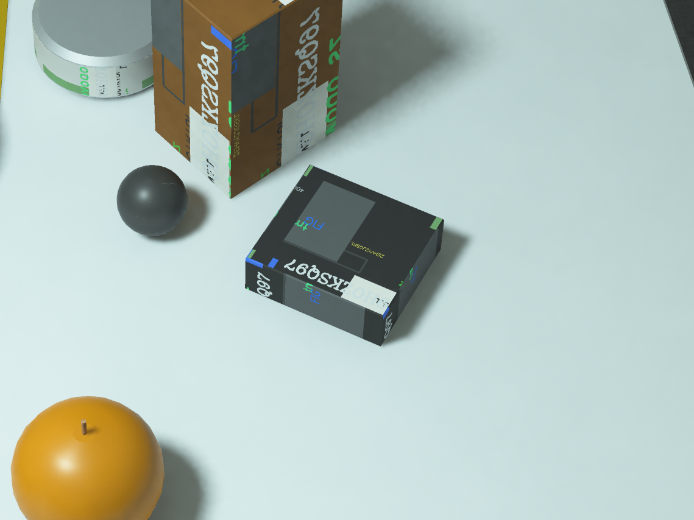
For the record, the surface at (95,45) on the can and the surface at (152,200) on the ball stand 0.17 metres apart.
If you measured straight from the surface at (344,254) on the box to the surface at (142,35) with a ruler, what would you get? 0.27 metres
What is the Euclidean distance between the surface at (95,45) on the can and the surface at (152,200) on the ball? 0.17 metres
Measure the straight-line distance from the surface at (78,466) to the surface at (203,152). 0.354 metres
